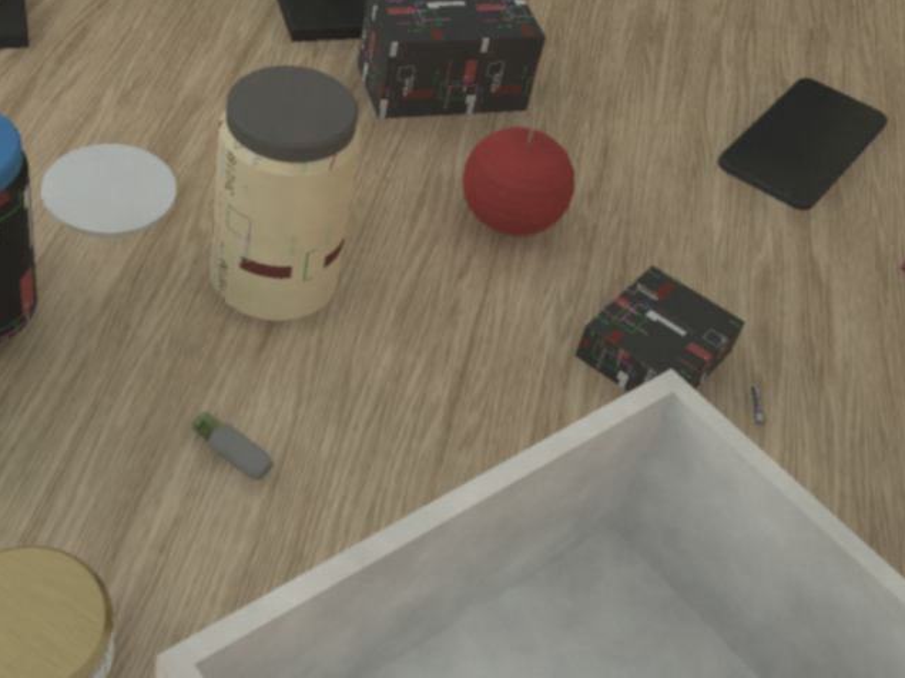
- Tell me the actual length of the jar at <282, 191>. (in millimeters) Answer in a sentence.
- I'd put the jar at <282, 191> at 159 millimetres.
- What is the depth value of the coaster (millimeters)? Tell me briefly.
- Somewhere near 892 millimetres.
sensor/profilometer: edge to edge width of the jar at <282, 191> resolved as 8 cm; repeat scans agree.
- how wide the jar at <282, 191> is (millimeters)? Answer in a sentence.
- I'll go with the given 80 millimetres.
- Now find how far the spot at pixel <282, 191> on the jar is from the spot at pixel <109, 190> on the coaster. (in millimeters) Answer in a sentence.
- I get 196 millimetres.
